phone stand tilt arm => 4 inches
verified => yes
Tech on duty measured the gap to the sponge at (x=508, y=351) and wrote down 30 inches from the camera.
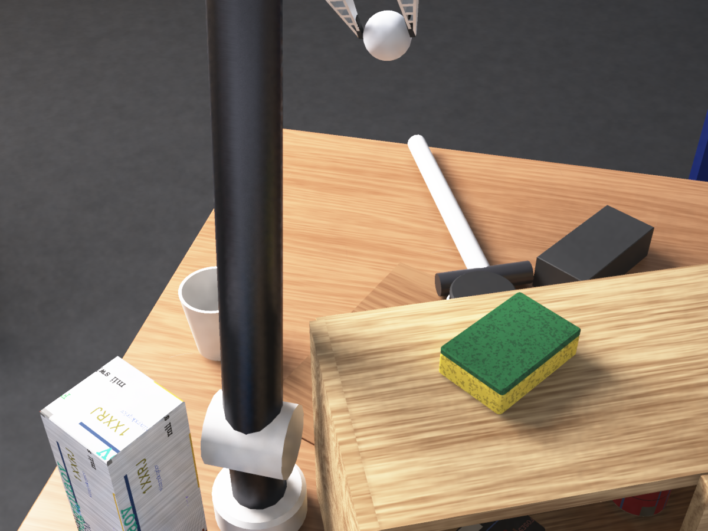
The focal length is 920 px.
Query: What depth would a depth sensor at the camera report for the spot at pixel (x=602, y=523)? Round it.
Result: ~37 inches
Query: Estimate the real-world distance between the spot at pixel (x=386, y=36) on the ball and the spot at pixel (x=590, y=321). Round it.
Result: ~22 inches
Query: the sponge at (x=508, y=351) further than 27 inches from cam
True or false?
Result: True
